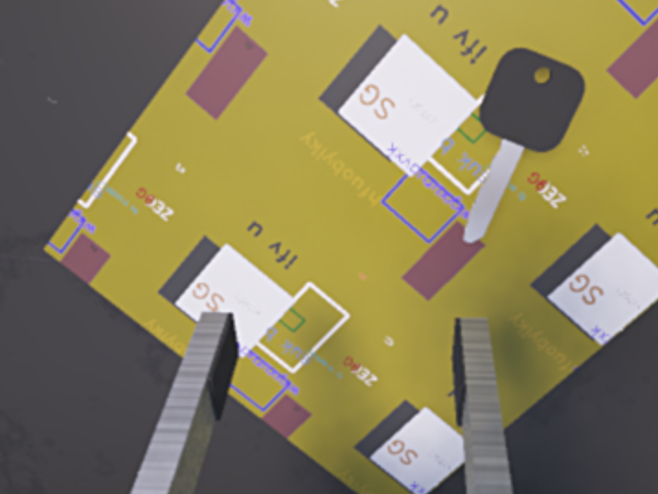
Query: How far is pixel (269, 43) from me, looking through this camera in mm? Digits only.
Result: 166
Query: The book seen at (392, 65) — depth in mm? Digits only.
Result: 162
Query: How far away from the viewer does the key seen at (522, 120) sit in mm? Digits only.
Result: 158
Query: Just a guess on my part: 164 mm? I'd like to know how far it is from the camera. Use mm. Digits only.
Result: 158
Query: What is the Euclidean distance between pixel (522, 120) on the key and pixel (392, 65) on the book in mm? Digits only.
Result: 36
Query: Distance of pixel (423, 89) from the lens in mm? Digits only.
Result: 163
